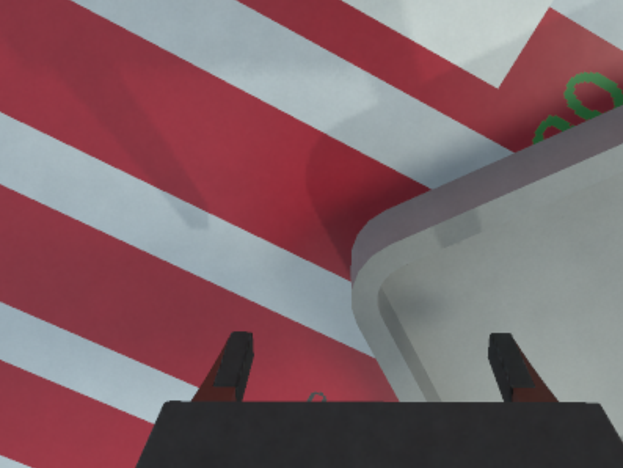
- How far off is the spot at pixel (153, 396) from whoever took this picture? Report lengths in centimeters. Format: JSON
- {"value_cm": 20}
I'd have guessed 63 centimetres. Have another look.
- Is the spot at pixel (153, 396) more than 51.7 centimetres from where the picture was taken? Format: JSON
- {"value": false}
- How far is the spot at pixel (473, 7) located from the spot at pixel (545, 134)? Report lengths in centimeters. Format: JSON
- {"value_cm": 3.9}
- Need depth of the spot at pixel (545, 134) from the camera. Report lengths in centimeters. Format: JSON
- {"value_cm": 15.8}
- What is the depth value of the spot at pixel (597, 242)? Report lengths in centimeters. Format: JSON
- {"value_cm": 16.6}
